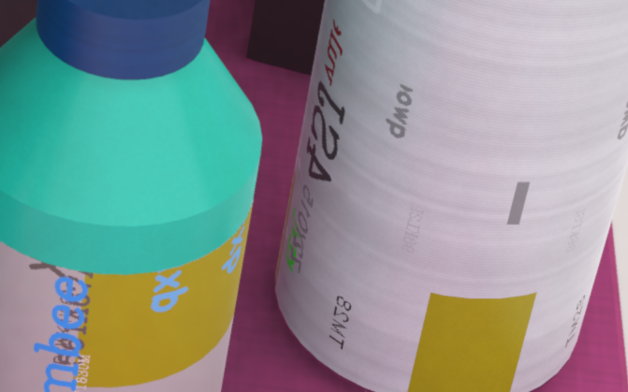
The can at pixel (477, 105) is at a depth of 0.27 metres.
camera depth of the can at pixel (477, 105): 0.27 metres.
